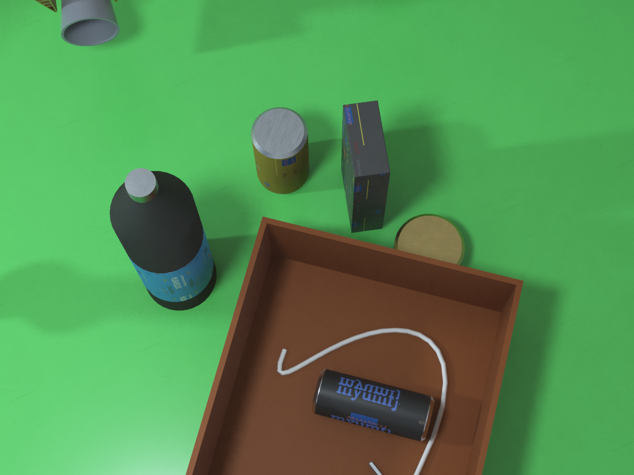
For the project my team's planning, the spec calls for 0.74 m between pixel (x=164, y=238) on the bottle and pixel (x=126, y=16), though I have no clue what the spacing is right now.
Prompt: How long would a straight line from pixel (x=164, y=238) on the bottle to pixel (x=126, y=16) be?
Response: Roughly 0.475 m.

